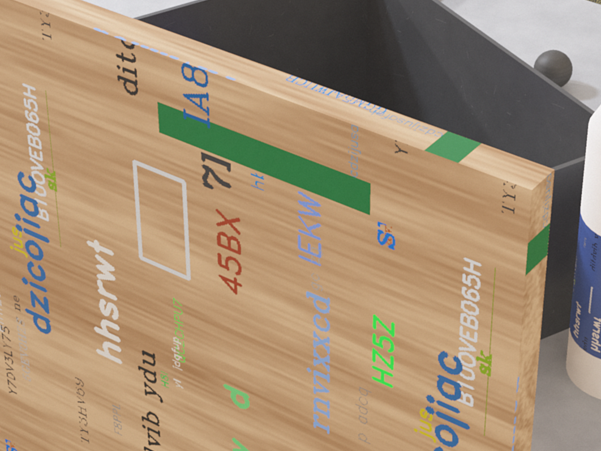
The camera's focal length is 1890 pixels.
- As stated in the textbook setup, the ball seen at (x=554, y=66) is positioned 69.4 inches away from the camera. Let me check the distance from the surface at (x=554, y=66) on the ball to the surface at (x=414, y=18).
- 7.5 inches
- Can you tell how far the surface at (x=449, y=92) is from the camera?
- 63.9 inches
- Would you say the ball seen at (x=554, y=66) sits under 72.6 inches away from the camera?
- yes
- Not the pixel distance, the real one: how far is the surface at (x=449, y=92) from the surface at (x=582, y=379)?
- 12.6 inches
